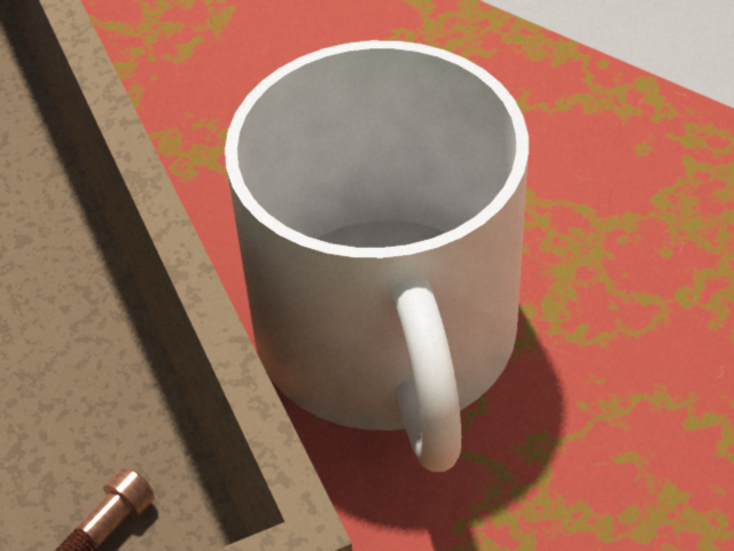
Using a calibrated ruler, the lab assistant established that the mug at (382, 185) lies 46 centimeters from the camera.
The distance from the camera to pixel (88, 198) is 49 centimeters.
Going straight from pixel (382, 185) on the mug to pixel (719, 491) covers 14 centimeters.
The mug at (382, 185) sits 46 centimeters from the camera.
